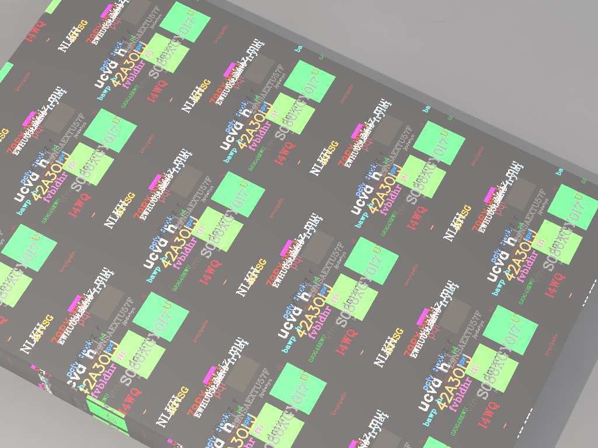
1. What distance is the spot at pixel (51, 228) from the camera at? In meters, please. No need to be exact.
0.55 m
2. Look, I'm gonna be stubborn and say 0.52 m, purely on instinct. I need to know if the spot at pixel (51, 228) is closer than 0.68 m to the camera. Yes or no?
yes
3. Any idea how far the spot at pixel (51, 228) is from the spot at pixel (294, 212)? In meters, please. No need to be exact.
0.09 m
